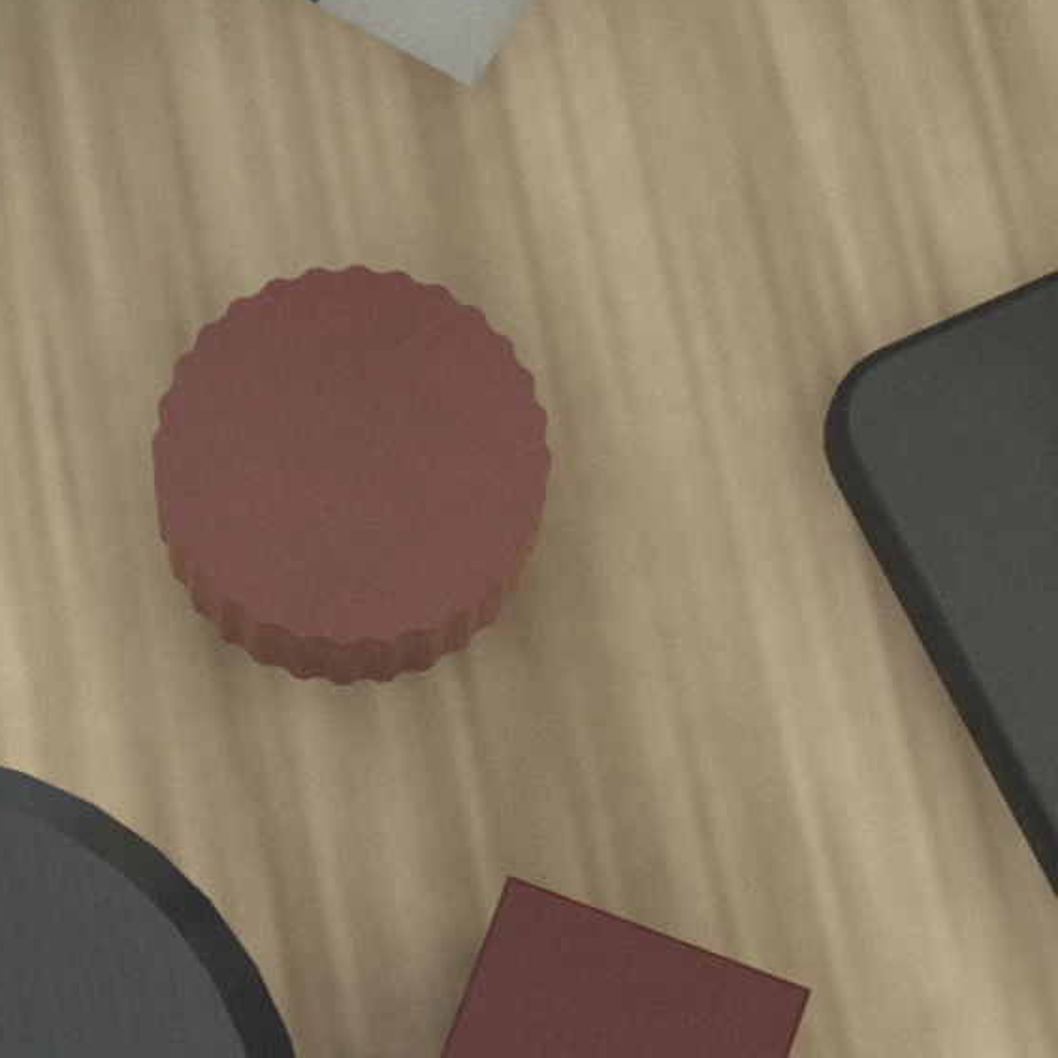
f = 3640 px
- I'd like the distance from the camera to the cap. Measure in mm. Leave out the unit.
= 406
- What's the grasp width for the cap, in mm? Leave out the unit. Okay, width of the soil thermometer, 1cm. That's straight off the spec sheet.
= 44
